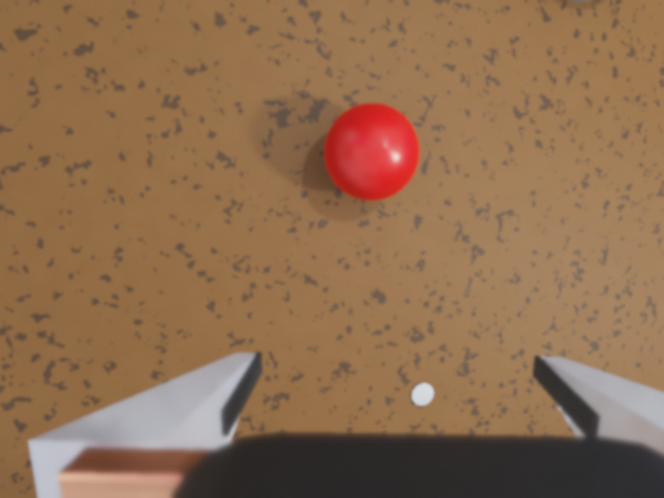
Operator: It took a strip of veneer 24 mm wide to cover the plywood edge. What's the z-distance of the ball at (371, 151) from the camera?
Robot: 229 mm
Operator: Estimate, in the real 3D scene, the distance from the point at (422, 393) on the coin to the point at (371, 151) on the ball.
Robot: 217 mm
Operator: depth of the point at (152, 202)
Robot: 274 mm
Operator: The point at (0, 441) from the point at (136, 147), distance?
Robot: 225 mm
